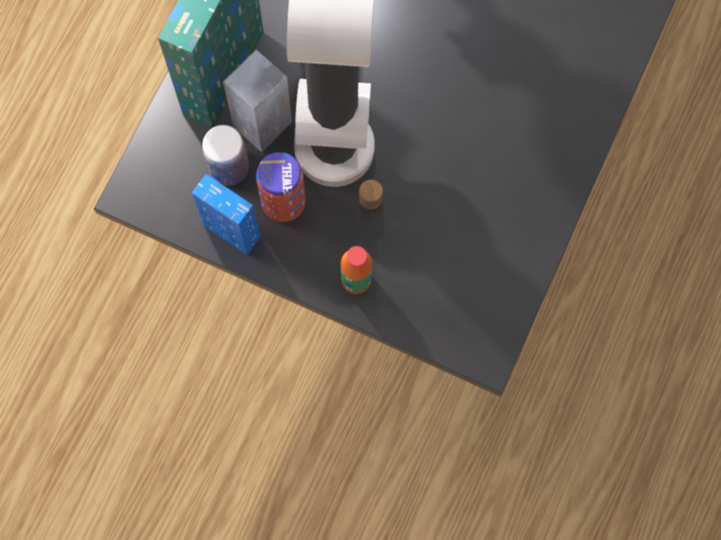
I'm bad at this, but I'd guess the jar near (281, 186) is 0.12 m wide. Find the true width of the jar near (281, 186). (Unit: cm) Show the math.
Distance ≈ 211.1 cm
Opposite edges: (259, 190), (303, 183)
Span in the image = √((303 − 259)² + (190 − 183)²) = 45 px
Focal length ≈ 1360 px
True span = distance × span in the image ÷ focal length = 211.1 × 45 ÷ 1360 = 7.0 cm
